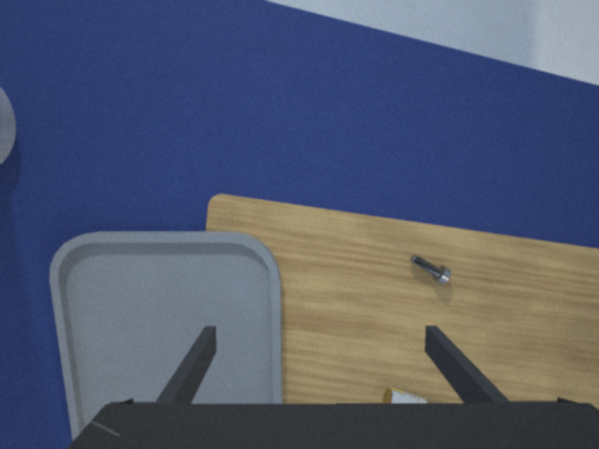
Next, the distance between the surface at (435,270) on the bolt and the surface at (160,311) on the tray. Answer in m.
Close to 0.241m.
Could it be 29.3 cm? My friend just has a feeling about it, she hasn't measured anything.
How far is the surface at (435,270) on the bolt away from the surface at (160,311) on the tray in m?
Roughly 0.241m.
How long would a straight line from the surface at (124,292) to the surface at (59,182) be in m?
Straight line: 0.108m.
